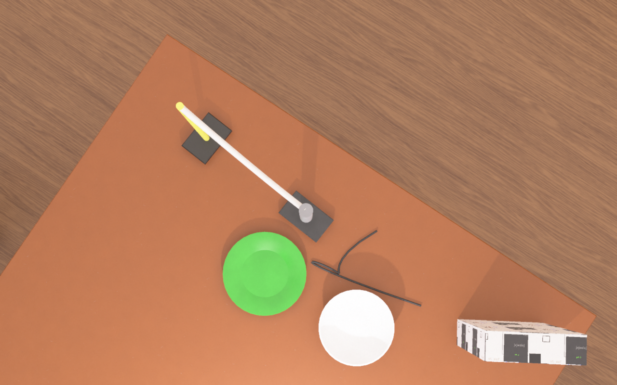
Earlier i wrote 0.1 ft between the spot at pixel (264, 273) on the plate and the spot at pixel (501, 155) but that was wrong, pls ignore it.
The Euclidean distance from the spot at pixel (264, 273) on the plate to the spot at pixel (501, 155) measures 4.1 ft.
